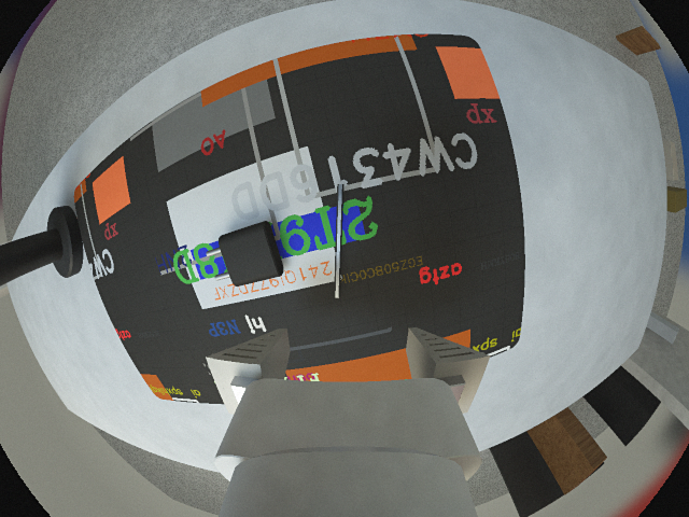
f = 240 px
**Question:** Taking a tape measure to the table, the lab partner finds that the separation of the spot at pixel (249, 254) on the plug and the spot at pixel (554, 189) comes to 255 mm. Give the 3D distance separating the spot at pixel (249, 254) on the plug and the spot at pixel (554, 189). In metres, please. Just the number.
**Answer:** 0.255

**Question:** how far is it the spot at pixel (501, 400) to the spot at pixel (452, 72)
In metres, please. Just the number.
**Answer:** 0.335

